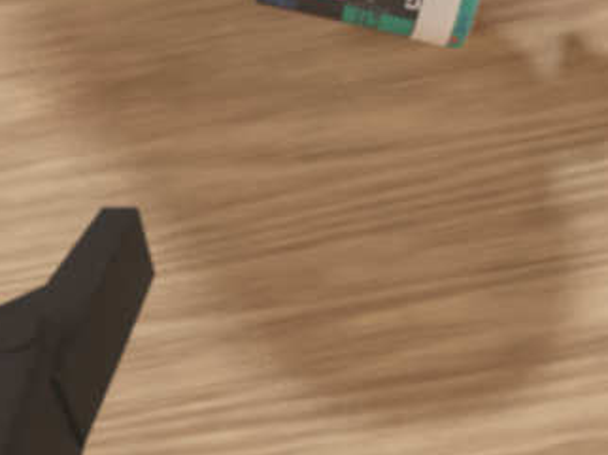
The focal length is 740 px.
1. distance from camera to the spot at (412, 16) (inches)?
roughly 7.8 inches
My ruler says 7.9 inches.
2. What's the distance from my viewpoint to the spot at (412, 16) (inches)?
7.9 inches
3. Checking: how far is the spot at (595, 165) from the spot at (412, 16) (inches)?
roughly 3.8 inches
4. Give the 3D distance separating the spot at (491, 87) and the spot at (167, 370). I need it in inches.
roughly 6.8 inches
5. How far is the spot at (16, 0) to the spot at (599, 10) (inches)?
roughly 7.4 inches
